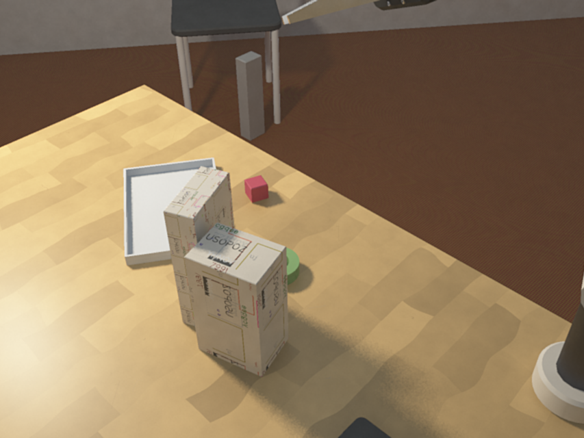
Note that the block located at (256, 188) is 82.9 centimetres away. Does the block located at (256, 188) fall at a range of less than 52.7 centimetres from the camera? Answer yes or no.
no
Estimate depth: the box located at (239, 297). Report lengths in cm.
57.5 centimetres
